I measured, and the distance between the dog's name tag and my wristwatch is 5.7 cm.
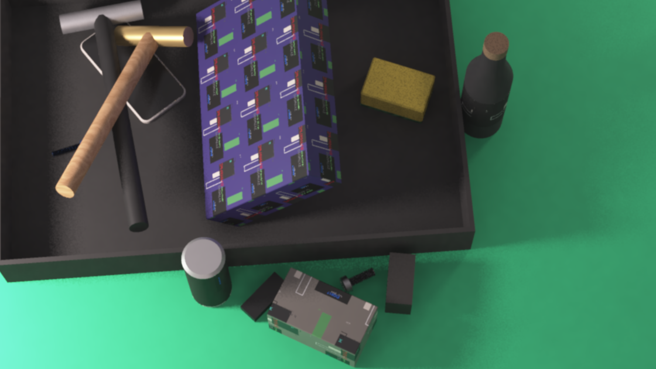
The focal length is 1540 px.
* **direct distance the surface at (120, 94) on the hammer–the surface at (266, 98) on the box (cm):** 20
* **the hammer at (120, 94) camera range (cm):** 198
